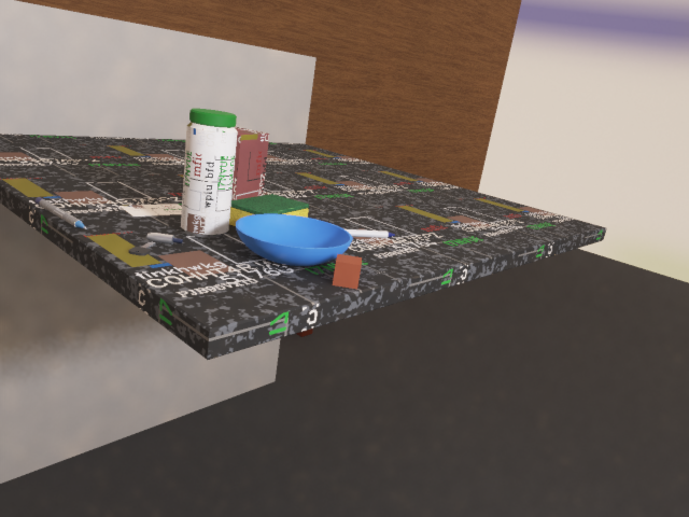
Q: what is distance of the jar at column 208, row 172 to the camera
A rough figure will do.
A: 67 centimeters
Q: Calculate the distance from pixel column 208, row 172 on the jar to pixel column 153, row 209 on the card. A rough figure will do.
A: 16 centimeters
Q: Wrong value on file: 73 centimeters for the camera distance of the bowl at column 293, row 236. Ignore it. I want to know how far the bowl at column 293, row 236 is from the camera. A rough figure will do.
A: 72 centimeters
